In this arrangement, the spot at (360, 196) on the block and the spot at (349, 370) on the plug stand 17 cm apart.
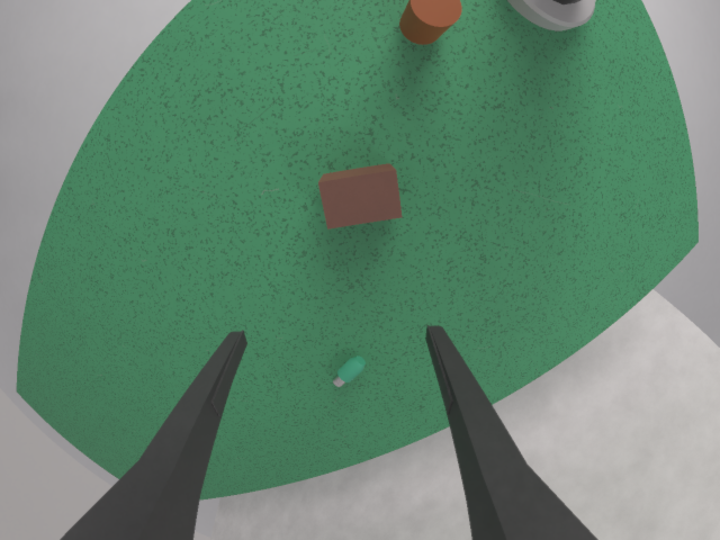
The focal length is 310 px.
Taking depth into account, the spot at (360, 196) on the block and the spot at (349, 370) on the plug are 17 cm apart.
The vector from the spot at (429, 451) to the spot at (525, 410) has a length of 21 cm.
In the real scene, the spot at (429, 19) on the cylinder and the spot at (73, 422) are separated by 86 cm, point to point.
